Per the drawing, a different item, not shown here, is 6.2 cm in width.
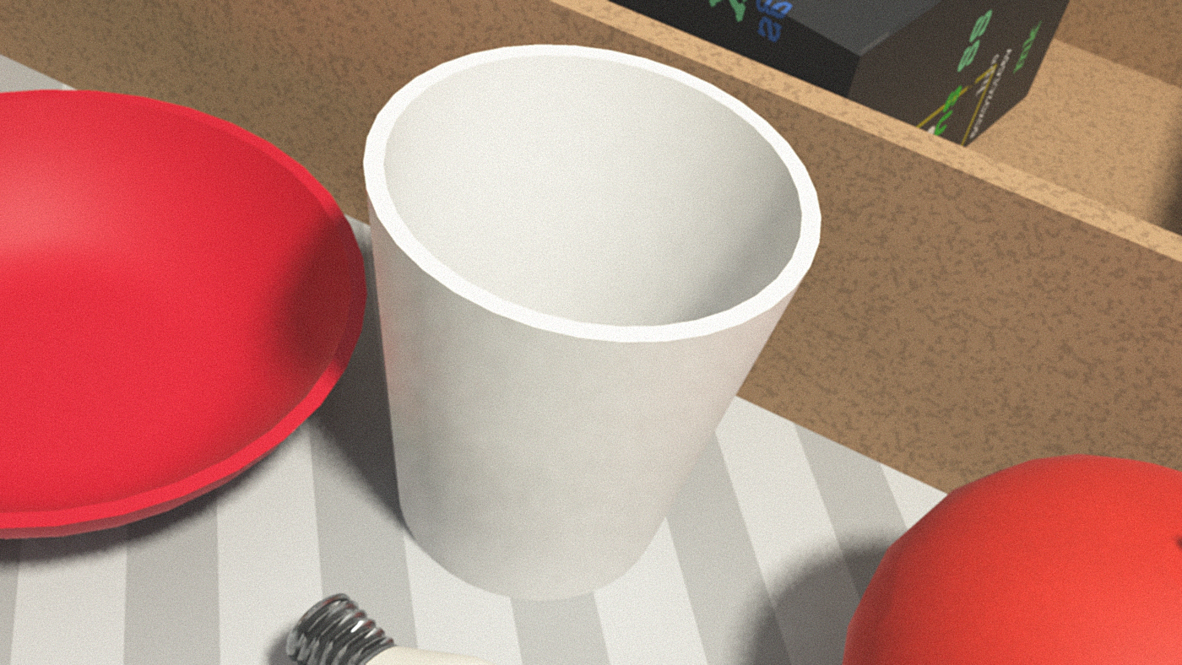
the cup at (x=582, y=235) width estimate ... 6.7 cm
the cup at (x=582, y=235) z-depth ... 28.1 cm
